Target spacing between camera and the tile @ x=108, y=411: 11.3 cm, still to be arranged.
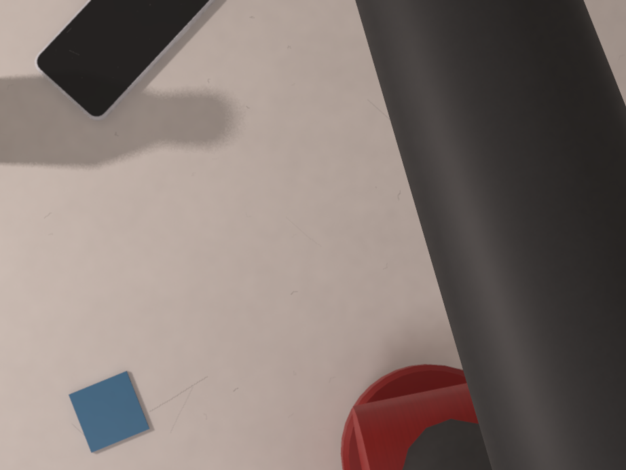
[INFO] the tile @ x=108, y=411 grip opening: 4.6 cm.
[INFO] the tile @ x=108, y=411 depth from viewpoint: 90.6 cm.
